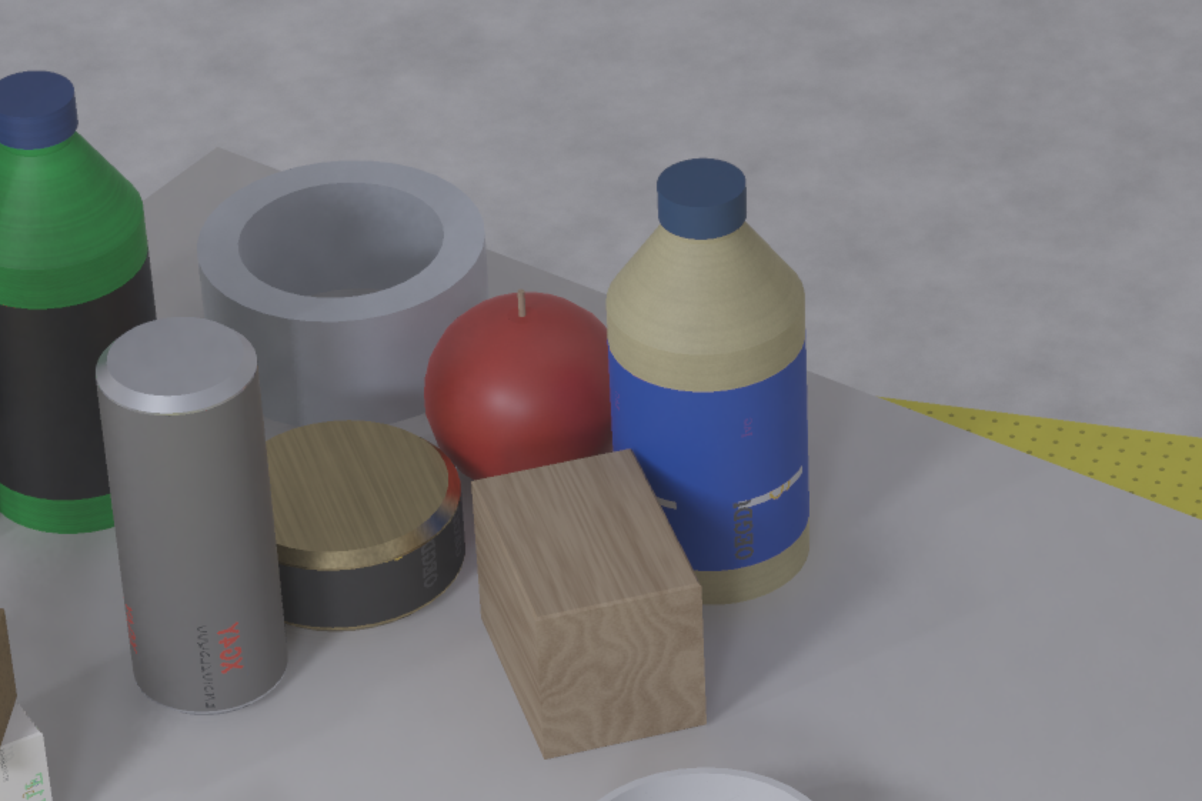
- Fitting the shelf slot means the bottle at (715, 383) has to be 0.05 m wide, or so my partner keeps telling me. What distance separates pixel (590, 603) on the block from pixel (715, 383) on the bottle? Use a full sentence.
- Pixel (590, 603) on the block and pixel (715, 383) on the bottle are 0.09 m apart.
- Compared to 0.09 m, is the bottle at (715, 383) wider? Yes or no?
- no
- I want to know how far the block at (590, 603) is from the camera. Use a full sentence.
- The block at (590, 603) has a depth from the camera of 1.67 m.
